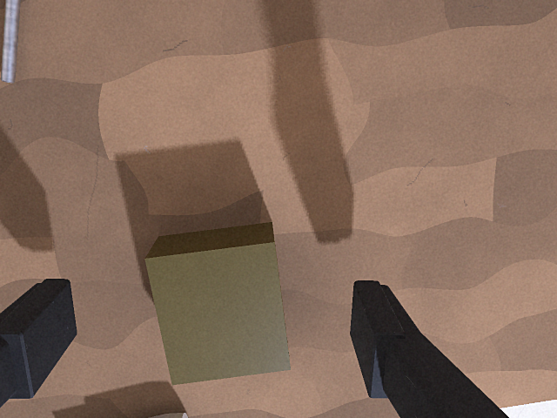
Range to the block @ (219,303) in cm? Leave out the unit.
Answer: 12.5
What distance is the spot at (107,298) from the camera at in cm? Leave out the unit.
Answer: 14.3
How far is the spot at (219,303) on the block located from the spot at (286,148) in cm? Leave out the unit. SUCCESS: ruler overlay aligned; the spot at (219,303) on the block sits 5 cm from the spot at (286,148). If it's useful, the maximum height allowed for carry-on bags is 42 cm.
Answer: 5
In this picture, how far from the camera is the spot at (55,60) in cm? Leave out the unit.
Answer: 12.9
